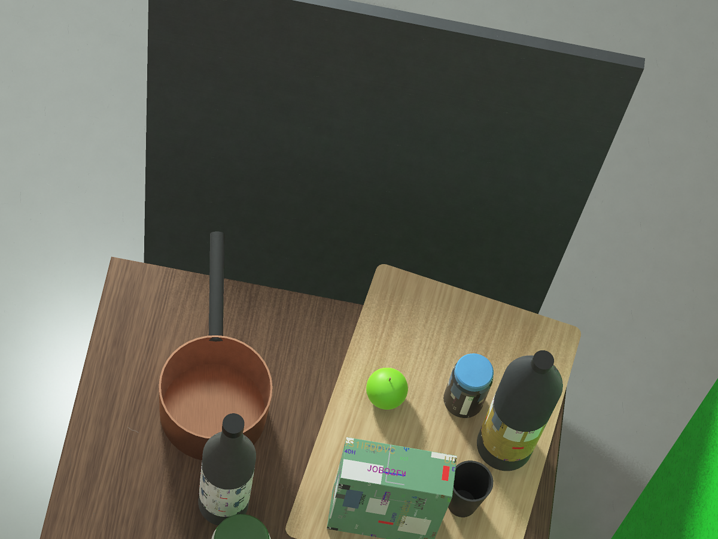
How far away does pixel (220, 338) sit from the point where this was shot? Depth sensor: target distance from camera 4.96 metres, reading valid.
4.96 metres

